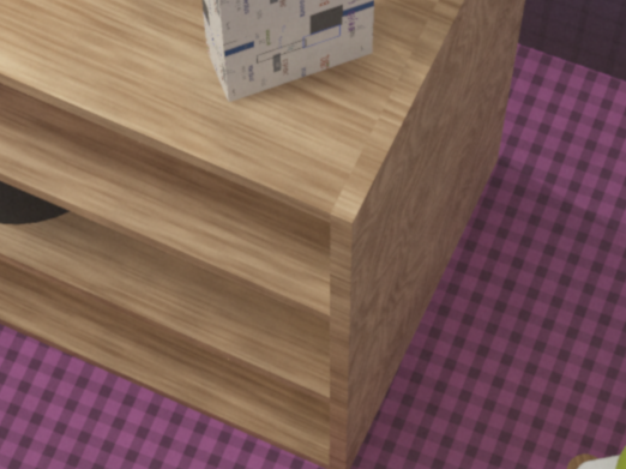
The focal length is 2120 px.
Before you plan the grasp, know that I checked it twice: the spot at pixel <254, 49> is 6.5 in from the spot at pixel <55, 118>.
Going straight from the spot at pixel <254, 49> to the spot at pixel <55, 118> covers 6.5 in.
